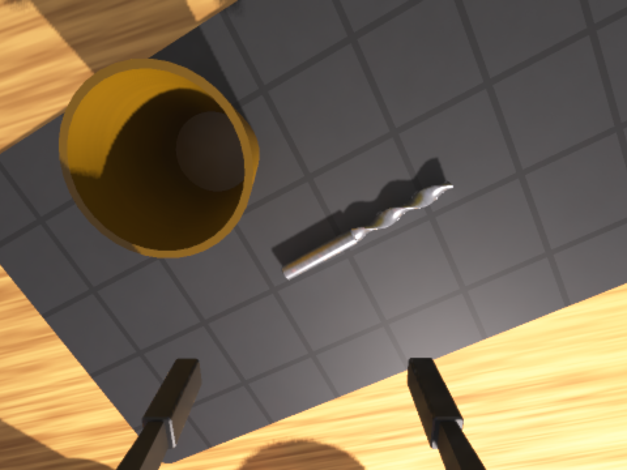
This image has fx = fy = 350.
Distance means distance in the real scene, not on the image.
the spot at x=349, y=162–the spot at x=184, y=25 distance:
4.4 inches
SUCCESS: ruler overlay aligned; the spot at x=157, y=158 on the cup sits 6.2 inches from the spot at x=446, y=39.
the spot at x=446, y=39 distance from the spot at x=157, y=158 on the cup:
6.2 inches
